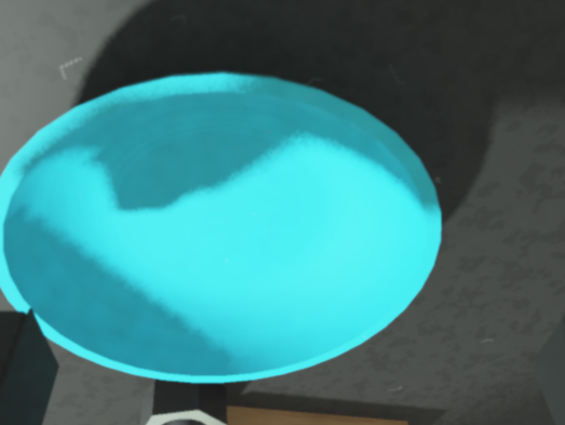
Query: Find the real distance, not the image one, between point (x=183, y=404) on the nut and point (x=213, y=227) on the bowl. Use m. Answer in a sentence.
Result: It's about 0.074 m.
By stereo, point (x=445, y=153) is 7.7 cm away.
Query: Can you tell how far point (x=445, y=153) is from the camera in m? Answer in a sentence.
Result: You said it's 0.077 m.
